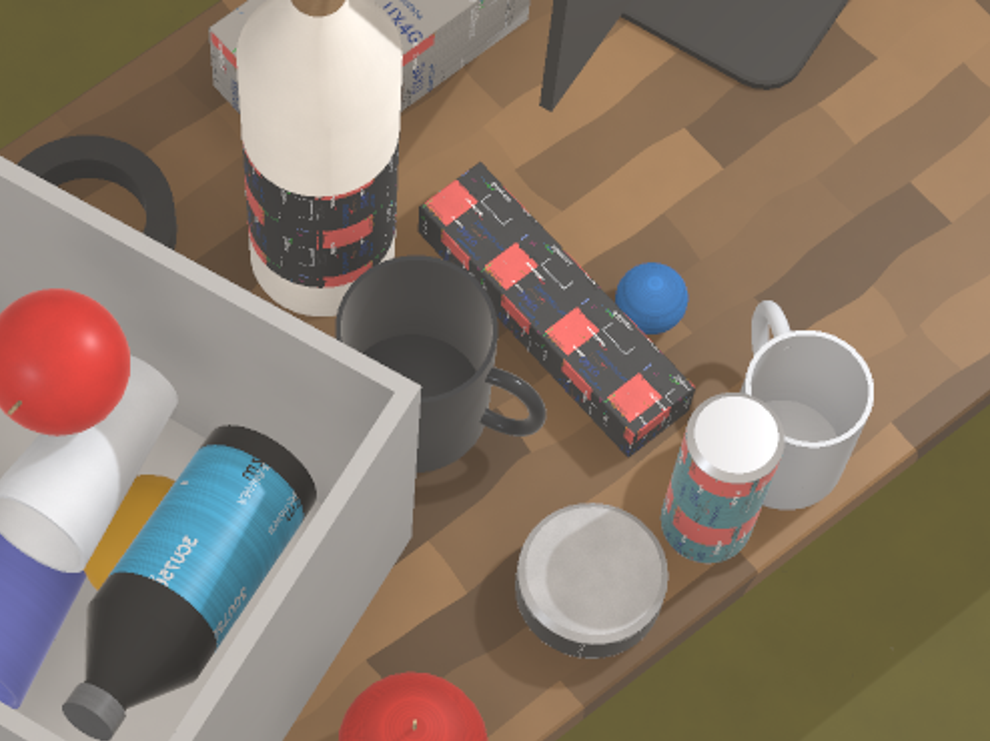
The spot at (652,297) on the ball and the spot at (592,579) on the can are 18 centimeters apart.
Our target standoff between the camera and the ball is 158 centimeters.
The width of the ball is 4 centimeters.
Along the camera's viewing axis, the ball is 160 centimeters out.
